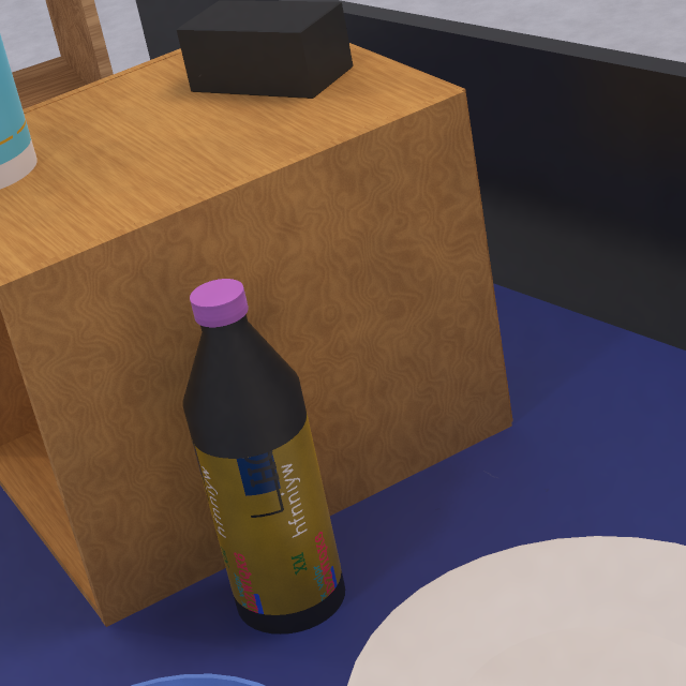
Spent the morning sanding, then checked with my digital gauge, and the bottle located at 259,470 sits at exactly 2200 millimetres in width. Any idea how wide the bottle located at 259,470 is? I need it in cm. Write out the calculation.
2200 millimetres can't be right, so I'll go by the picture.
Depth ~ 88.5 cm
Opposite edges: (200, 470), (312, 441)
Span in pixels = sqrt((312 - 200)**2 + (470 - 441)**2) = 116 px
Focal length ~ 1560 px
Physical span = depth * span in pixels / focal length = 88.5 * 116 / 1560 = 6.6 cm
